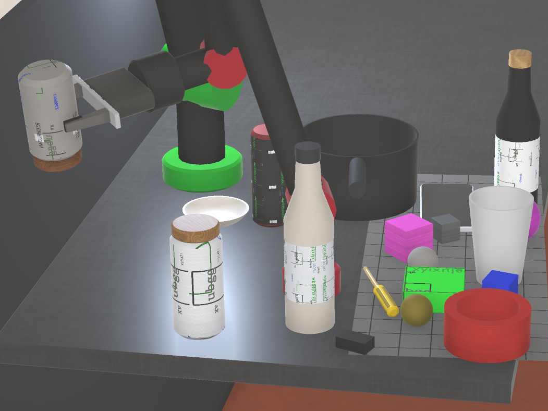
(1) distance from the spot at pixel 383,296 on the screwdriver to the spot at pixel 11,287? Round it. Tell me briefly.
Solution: About 50cm.
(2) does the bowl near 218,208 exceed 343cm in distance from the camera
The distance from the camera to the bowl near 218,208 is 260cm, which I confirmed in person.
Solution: no
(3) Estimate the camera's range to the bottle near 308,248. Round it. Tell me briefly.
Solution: 221cm.
